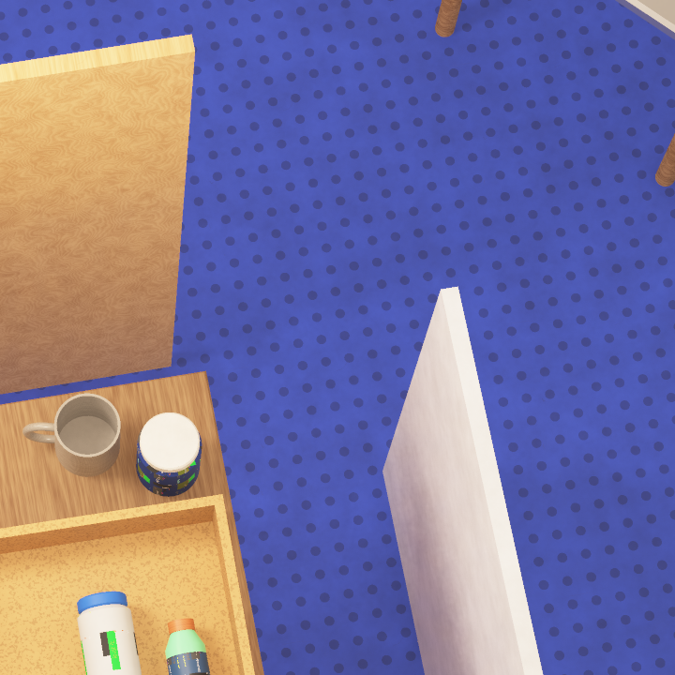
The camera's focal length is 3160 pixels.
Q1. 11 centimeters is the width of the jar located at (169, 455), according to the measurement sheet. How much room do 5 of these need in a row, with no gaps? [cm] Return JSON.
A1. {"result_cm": 55}

